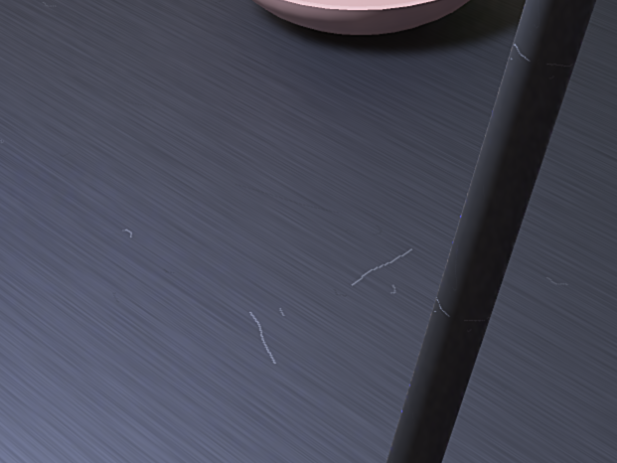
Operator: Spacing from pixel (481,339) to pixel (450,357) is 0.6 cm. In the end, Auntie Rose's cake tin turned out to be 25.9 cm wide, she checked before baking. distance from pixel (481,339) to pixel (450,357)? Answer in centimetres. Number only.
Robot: 0.6
